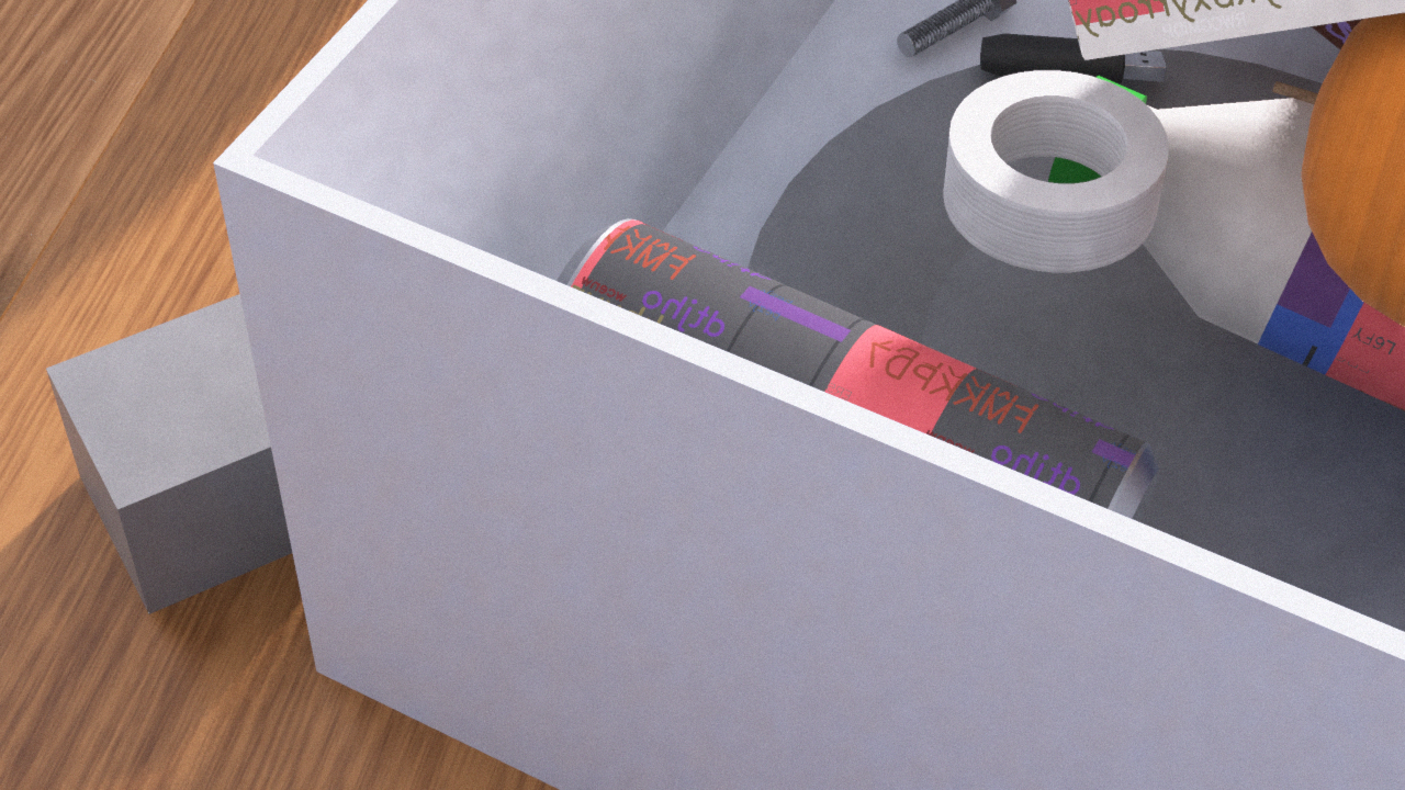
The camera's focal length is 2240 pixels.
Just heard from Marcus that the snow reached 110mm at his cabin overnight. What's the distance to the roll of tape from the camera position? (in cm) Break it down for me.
True size ≈ 4.9 cm
Endpoints: (947, 158), (1162, 184)
Apparent size = √((1162 - 947)² + (184 - 158)²) = 217 px
Depth = focal length × true size / apparent size = 2240 × 4.9 / 217 = 50.6 cm
